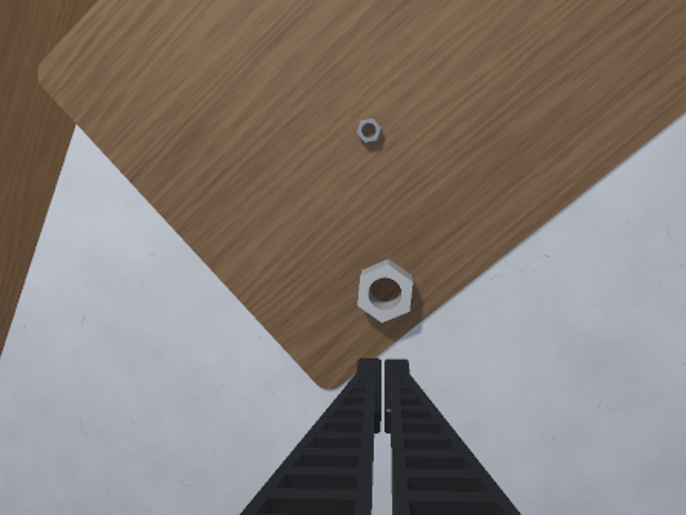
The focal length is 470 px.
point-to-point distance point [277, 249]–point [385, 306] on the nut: 0.08 meters
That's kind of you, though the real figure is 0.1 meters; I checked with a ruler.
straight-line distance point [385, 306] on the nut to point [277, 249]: 0.1 meters
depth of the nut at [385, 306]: 0.38 meters
